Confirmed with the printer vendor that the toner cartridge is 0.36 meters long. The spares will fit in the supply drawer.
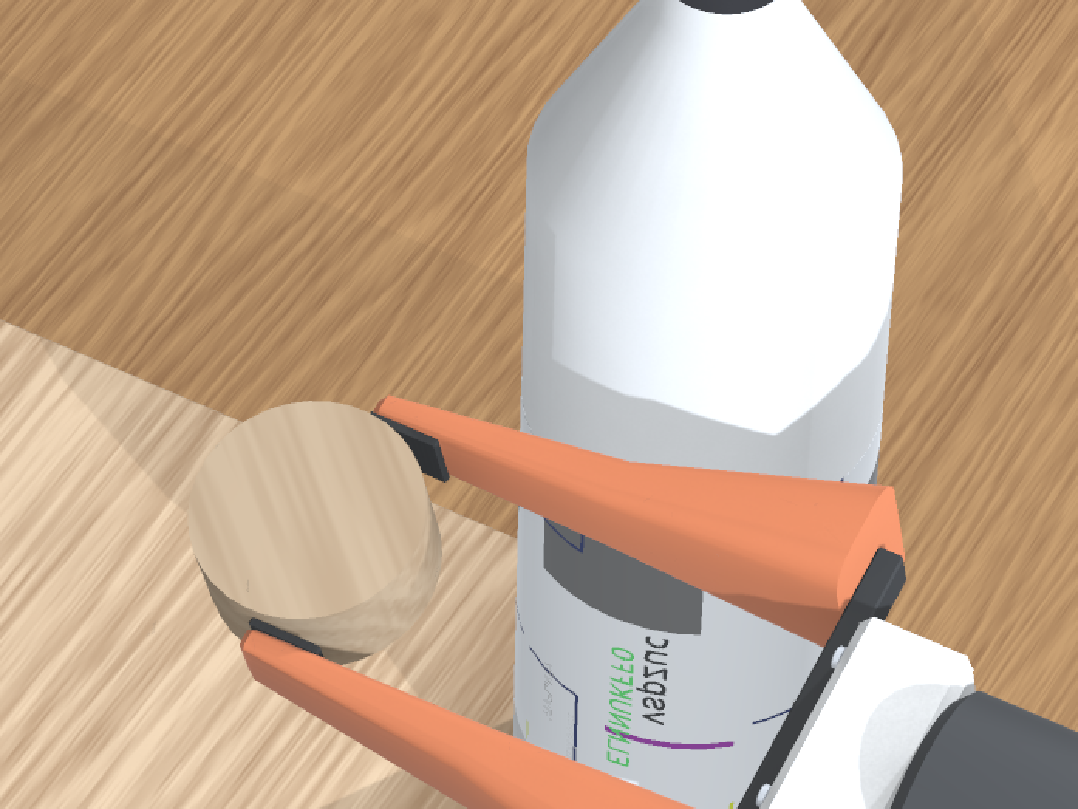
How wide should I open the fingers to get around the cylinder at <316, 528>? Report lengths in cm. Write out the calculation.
Depth: about 134.4 cm
Edge pixels: (202, 571), (428, 496)
Size in the image = sqrt((428 - 202)^2 + (571 - 496)^2) = 238 px
Focal length: about 6400 px
Physical size = depth * size in the image / focal length = 134.4 * 238 / 6400 = 5.0 cm
